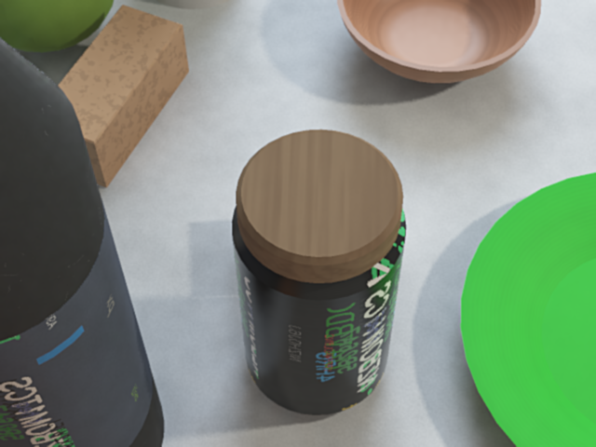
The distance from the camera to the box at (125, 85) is 47.7 cm.
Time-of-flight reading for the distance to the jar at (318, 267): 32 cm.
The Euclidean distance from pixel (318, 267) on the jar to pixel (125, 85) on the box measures 19.4 cm.
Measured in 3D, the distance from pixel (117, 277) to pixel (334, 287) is 7.1 cm.
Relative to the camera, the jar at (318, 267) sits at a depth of 32 cm.
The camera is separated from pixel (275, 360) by 38 cm.
